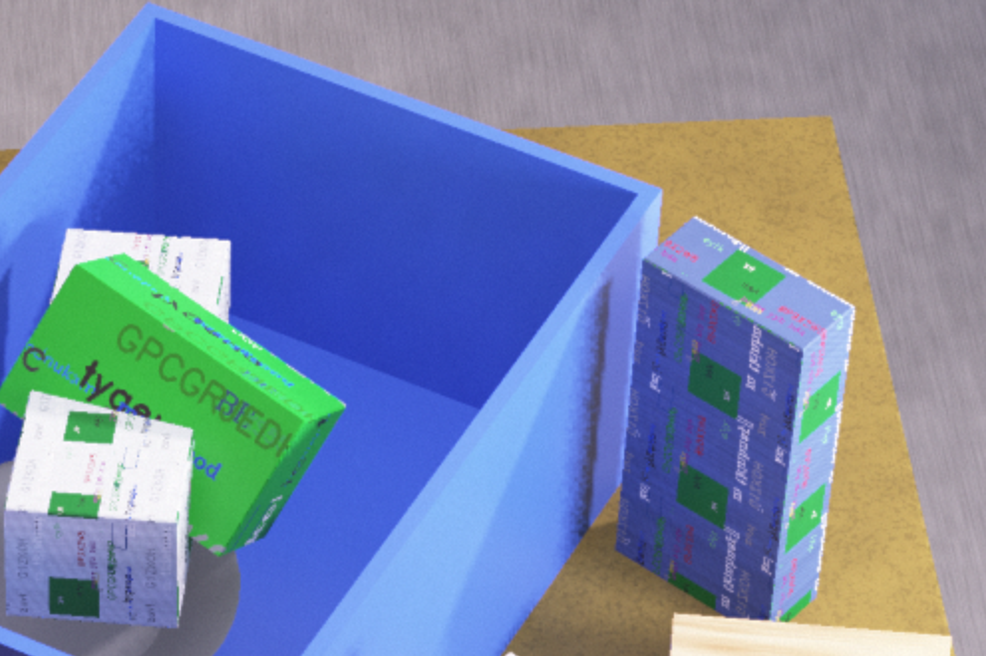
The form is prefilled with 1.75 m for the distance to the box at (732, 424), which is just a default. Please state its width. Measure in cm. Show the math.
Depth ~ 237.8 cm
Endpoints: (629, 406), (838, 434)
Size in the image = sqrt((838 - 629)**2 + (434 - 406)**2) = 211 px
Focal length ~ 5390 px
Physical size = depth * size in the image / focal length = 237.8 * 211 / 5390 = 9.3 cm
